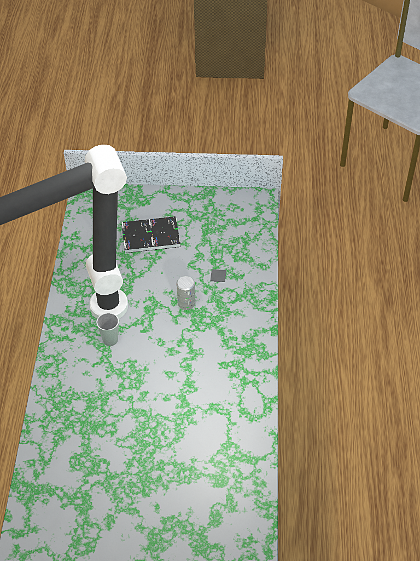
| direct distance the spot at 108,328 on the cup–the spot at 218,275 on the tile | 0.47 metres |
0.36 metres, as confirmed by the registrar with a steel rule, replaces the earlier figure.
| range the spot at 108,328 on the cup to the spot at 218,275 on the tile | 0.36 metres |
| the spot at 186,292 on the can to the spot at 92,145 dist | 1.36 metres |
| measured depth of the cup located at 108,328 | 2.55 metres |
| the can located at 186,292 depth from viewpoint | 2.55 metres |
